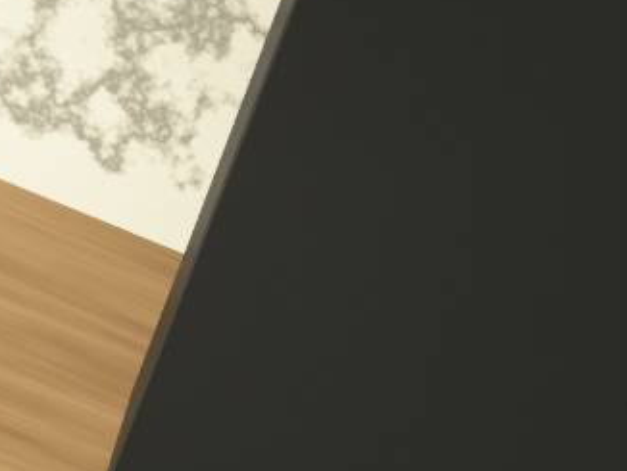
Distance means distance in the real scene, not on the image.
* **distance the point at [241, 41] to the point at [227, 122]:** 2.8 cm
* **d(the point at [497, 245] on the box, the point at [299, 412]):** 7.5 cm
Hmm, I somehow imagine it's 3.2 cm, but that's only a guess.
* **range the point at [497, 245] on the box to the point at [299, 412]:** 7.5 cm
